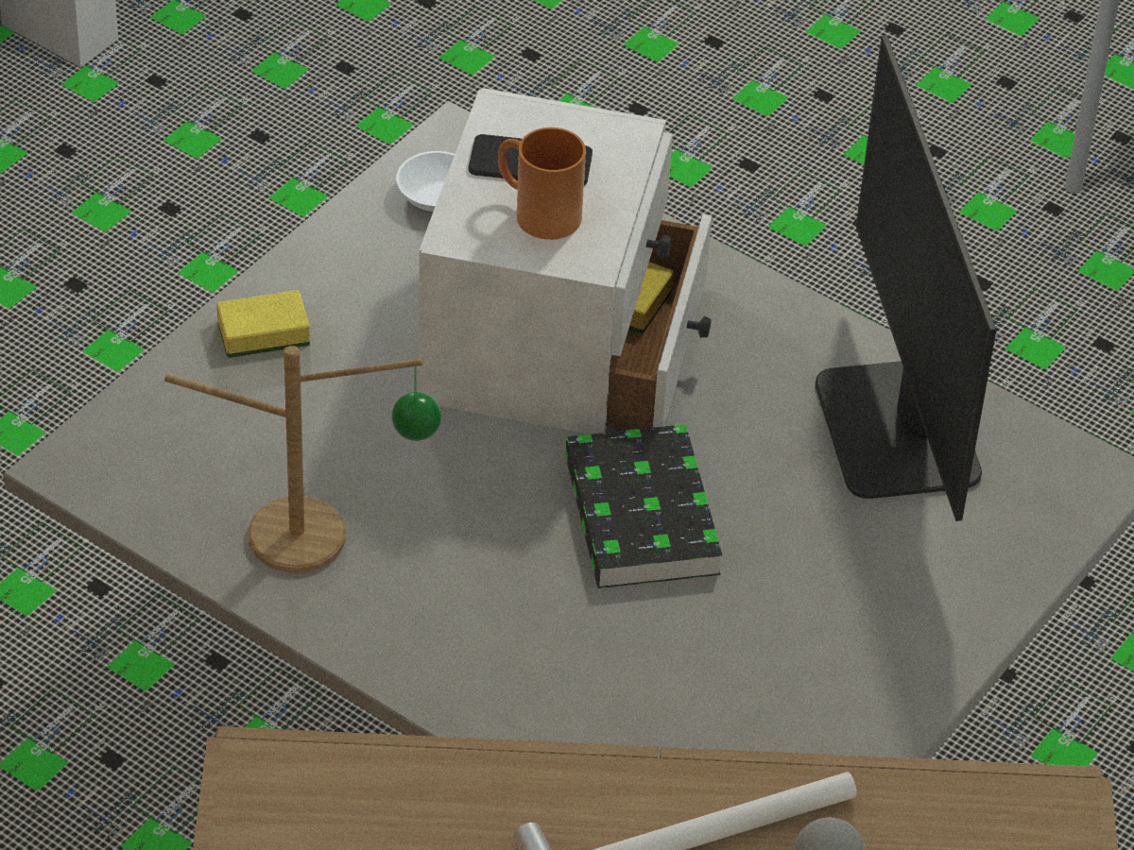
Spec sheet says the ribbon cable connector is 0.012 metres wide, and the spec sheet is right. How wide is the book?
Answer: 0.16 metres
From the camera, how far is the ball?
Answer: 3.86 metres
